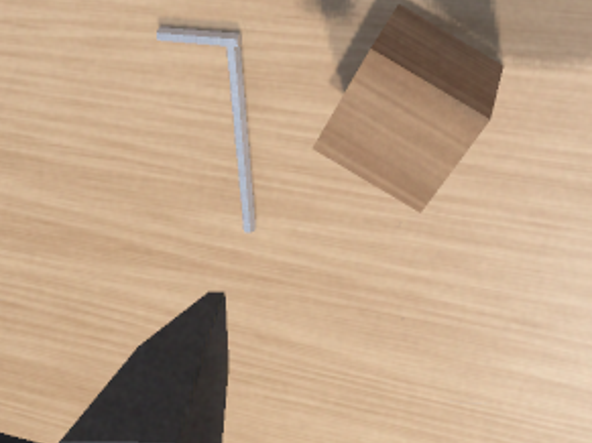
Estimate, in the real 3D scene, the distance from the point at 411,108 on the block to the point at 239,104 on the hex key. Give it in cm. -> 8.1
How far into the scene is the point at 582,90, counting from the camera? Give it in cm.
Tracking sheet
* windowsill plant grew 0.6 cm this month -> 24.7
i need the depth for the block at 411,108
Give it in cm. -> 22.5
